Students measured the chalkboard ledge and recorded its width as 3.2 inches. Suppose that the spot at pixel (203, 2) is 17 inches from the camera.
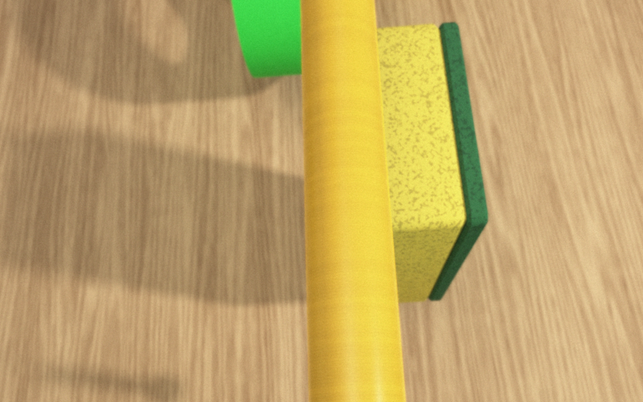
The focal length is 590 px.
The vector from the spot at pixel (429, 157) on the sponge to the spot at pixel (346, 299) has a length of 3.2 inches.
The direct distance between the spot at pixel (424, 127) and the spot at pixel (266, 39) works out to 5.2 inches.
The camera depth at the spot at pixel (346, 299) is 4.4 inches.
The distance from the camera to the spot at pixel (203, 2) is 17 inches.
